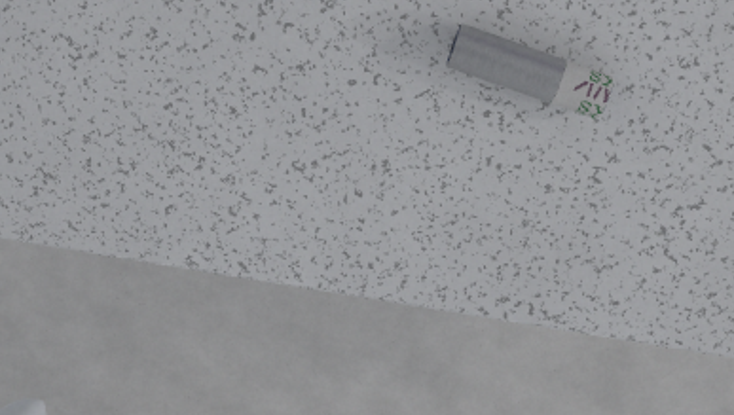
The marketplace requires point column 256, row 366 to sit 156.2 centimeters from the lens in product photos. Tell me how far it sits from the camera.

120.7 centimeters

